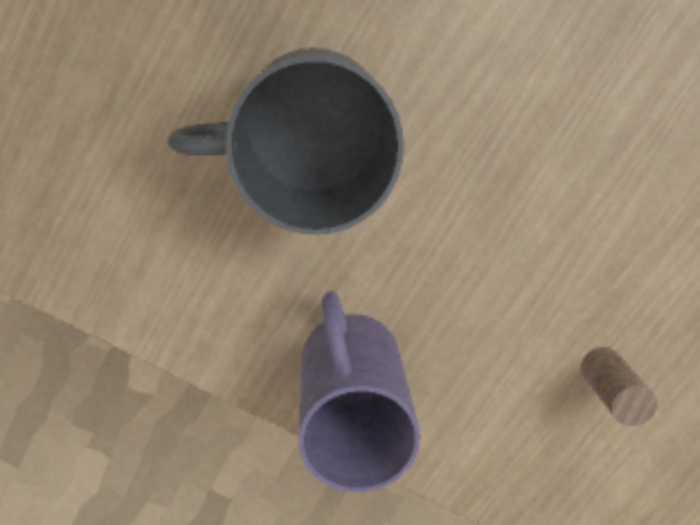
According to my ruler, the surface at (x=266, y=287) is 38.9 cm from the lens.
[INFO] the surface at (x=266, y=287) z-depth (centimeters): 38.9
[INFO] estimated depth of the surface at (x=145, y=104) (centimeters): 35.8
